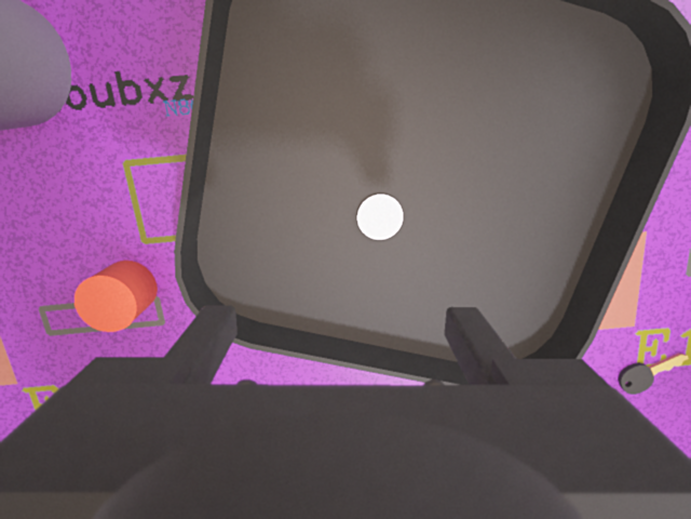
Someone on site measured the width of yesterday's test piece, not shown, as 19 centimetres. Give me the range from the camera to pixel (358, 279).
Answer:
21.1 centimetres.
